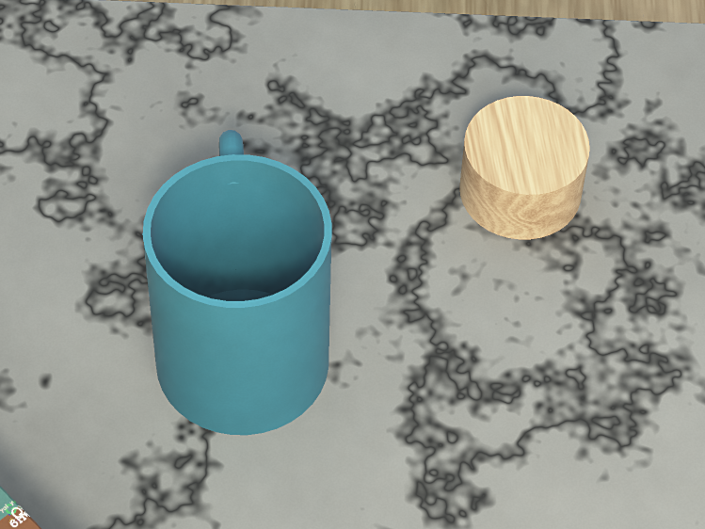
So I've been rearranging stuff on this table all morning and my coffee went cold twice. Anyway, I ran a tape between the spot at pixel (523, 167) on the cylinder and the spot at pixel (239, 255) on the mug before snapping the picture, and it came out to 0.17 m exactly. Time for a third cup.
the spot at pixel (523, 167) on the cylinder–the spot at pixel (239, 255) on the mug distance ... 0.17 m.
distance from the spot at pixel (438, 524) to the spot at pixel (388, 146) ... 0.253 m.
